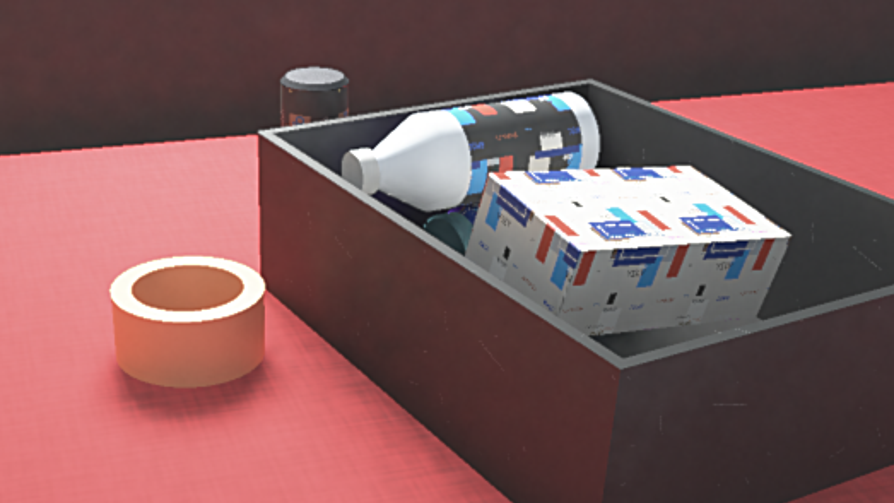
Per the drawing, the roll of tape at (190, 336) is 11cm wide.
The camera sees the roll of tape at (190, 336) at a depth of 90.9cm.
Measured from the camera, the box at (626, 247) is 79.9cm away.
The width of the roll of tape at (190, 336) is 11cm.
